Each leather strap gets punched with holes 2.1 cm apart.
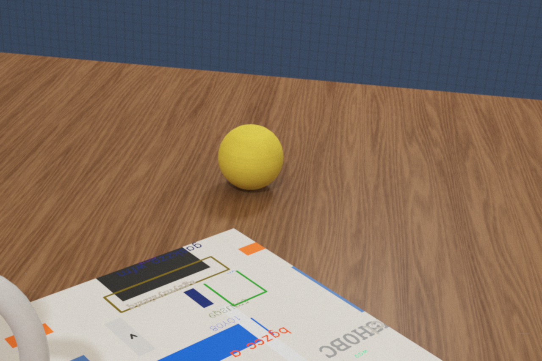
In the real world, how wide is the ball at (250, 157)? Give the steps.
Distance from the camera ≈ 52.7 cm
Edge pixels: (218, 157), (283, 157)
Span in the image = 283 − 218 = 65 px
Focal length ≈ 820 px
Physical span = distance from the camera × span in the image ÷ focal length = 52.7 × 65 ÷ 820 = 4.2 cm
